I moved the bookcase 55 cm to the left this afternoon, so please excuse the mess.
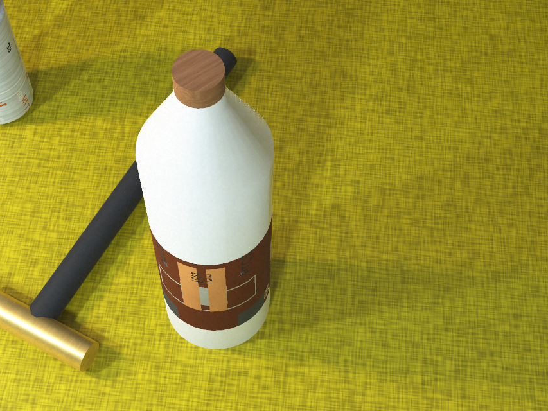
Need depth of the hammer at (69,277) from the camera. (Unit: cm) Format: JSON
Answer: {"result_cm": 77.1}
